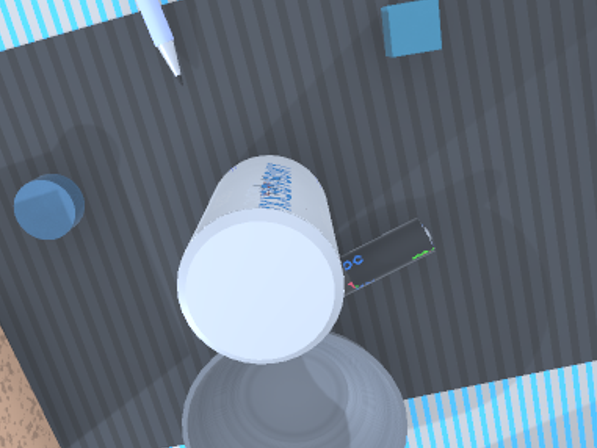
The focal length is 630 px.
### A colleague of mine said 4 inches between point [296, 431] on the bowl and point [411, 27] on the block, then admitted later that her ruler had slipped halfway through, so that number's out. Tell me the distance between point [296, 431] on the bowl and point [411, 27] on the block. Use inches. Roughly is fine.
About 10 inches apart.

